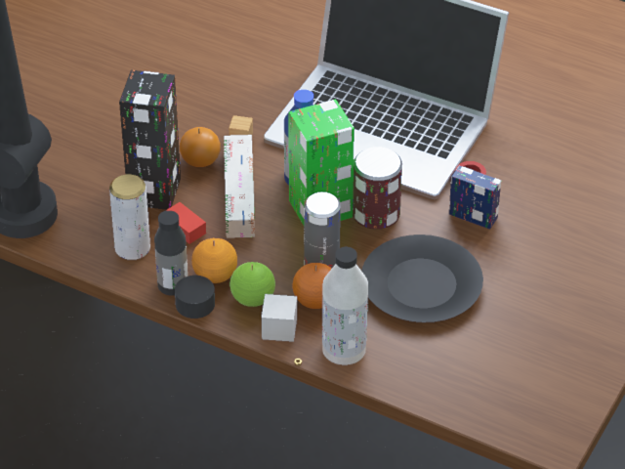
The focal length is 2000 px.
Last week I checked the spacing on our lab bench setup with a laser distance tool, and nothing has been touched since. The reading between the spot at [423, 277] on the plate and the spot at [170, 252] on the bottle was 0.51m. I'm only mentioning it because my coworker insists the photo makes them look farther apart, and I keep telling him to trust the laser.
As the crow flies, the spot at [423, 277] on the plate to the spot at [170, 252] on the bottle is 0.51m.
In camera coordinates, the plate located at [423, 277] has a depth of 3.98m.
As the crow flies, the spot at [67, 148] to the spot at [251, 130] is 0.39m.
